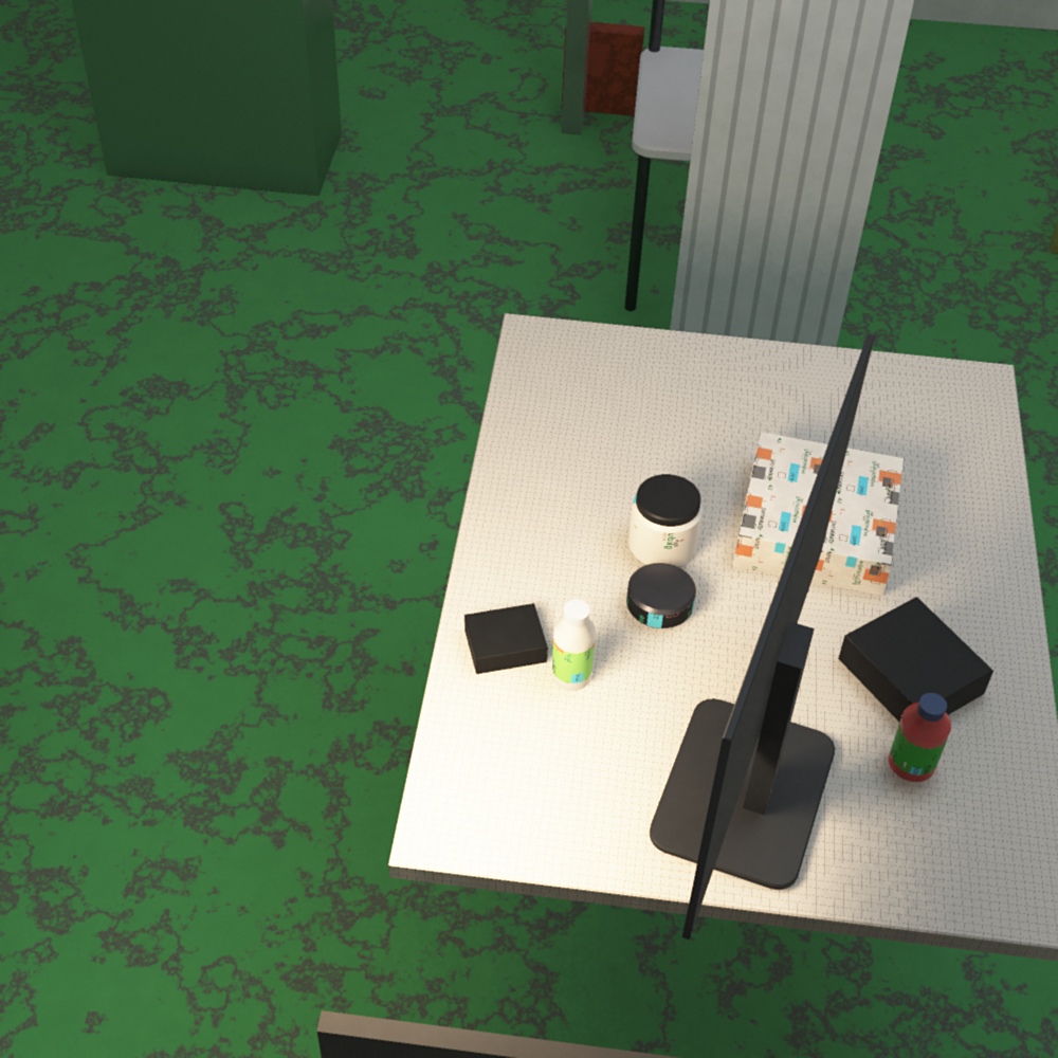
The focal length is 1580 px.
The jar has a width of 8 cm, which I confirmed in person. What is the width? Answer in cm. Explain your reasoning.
True span ~ 8.0 cm (from the question)
Answer: 8.0 cm
